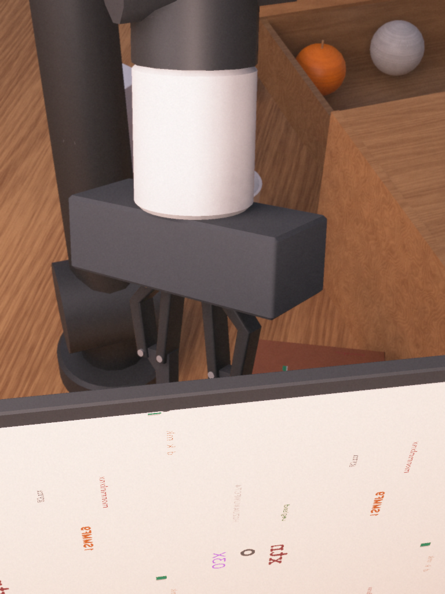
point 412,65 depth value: 112.5 centimeters
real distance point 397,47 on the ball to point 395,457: 79.5 centimeters
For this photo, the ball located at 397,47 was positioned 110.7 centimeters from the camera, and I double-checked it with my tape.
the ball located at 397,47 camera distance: 110.7 centimeters
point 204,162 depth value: 48.2 centimeters
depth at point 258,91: 132.6 centimeters
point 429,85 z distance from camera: 114.3 centimeters
